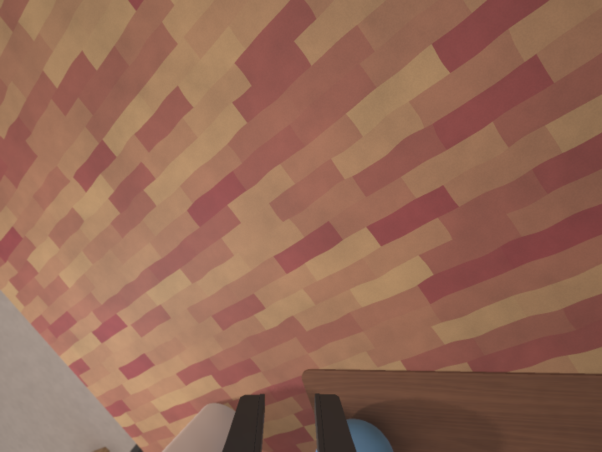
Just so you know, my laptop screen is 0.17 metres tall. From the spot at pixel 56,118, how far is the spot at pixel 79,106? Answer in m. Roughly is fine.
The distance is about 0.03 metres.
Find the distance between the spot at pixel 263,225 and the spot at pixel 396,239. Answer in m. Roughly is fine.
About 0.1 metres apart.
